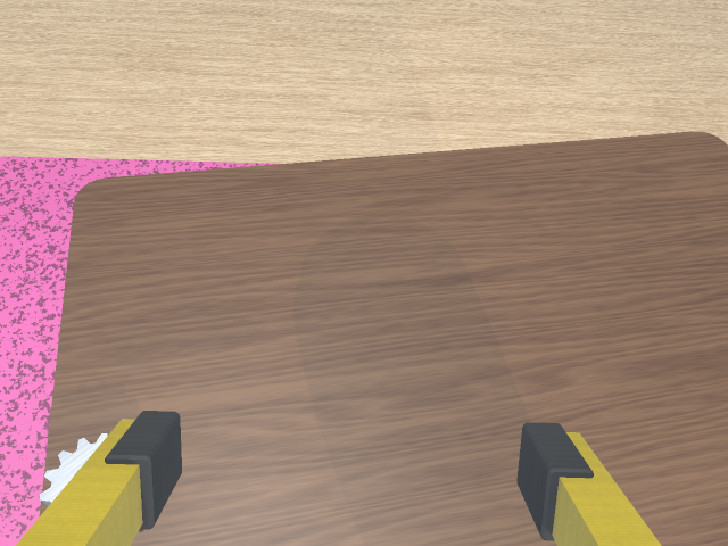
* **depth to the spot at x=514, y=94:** 1.36 metres
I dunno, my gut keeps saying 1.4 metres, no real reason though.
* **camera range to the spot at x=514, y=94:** 1.36 metres
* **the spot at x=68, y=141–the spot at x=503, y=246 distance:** 1.12 metres
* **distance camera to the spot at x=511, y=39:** 1.48 metres
